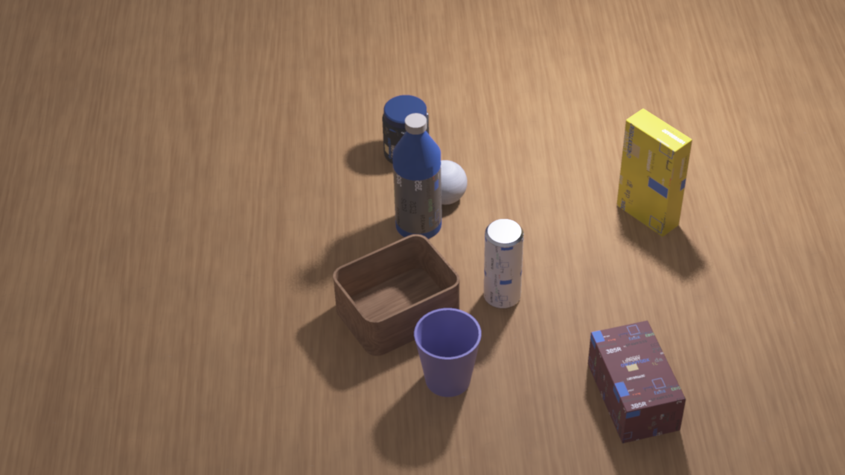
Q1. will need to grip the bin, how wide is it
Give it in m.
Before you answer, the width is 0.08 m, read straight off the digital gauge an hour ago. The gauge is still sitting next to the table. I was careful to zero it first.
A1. 0.08 m.

